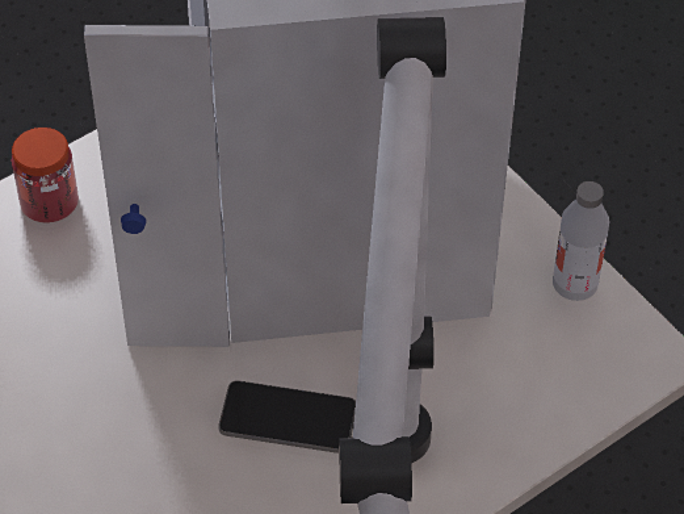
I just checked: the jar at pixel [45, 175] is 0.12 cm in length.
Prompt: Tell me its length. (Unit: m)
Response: Roughly 0.12 m. The 0.12 cm figure must have the wrong number or unit.

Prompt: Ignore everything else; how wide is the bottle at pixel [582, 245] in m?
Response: Around 0.05 m across.

